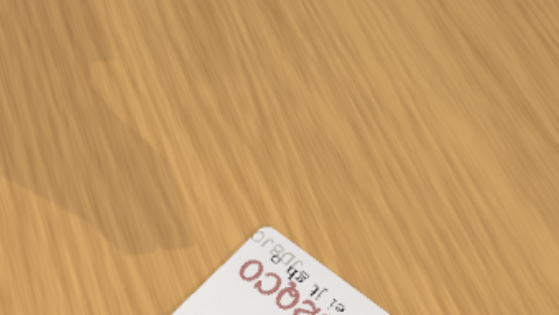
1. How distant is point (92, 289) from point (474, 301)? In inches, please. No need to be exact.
4
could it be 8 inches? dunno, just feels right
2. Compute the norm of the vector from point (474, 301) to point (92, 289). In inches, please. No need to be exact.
4
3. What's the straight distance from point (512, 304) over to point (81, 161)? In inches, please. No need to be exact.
5
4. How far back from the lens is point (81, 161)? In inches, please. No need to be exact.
10
